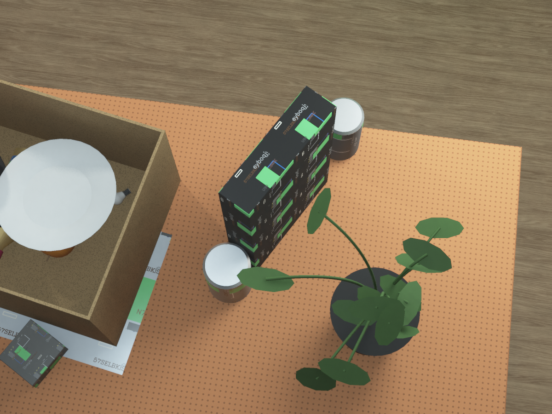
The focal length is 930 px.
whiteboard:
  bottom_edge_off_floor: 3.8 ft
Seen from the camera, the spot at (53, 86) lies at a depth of 8.4 ft.
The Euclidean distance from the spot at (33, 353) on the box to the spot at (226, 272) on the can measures 1.1 ft.
